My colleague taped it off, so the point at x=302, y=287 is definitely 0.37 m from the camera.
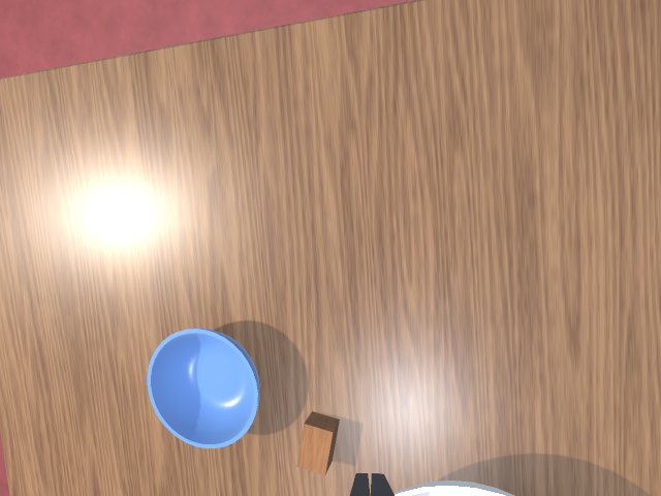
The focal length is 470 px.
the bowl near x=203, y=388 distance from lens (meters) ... 0.399
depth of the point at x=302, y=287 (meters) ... 0.37
